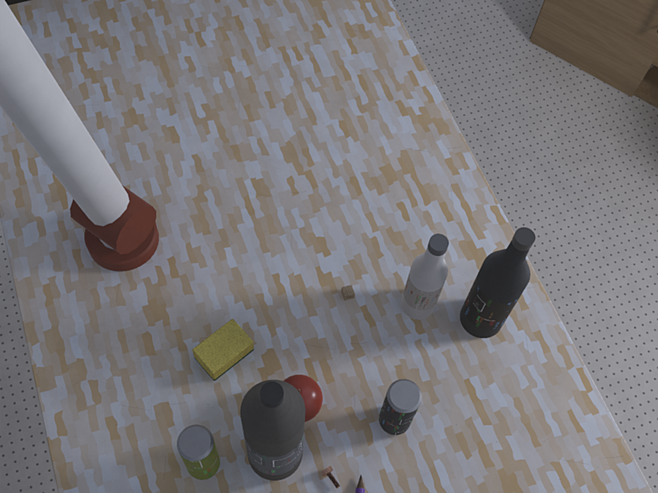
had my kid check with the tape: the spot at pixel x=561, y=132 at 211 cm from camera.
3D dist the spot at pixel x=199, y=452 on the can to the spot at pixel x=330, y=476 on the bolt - 18 cm
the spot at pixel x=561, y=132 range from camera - 211 cm
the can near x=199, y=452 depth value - 90 cm
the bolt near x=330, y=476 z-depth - 99 cm
